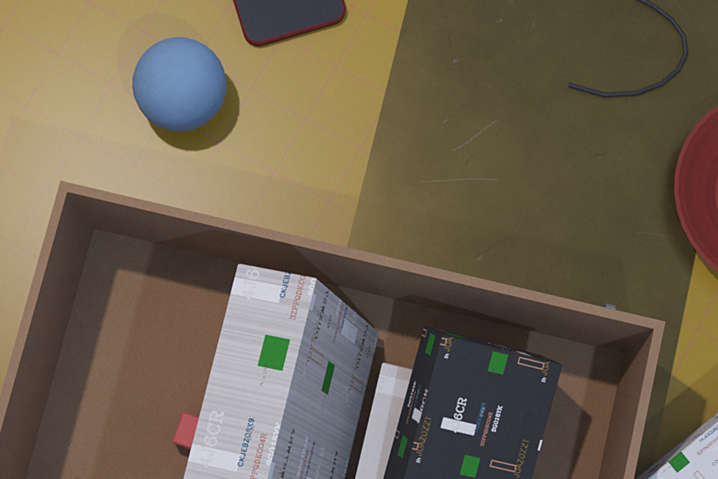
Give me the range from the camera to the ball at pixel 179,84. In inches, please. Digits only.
45.1
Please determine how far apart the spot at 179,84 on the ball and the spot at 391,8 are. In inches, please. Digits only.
7.1
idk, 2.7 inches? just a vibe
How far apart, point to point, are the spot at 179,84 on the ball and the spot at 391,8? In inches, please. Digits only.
7.1
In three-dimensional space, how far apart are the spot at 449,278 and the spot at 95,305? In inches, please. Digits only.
10.7
